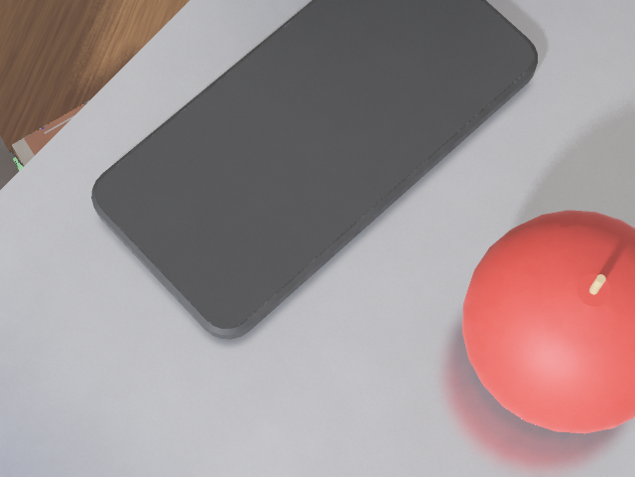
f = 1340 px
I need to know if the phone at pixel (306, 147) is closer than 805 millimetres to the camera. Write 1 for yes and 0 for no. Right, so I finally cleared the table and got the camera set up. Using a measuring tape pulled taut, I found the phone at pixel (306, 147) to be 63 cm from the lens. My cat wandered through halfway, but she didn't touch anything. 1
